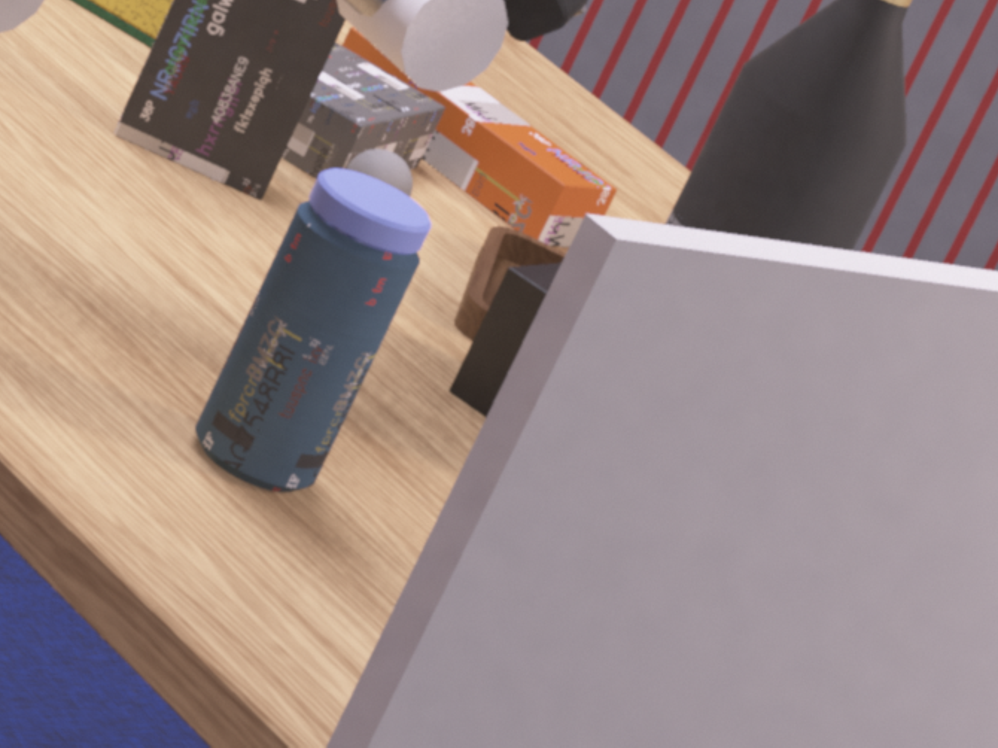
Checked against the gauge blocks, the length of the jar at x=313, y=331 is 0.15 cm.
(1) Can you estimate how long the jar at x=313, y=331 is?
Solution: I think there's been a mix-up: it looks like 0.15 m, not 0.15 cm.
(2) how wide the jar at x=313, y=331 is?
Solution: approximately 0.06 m
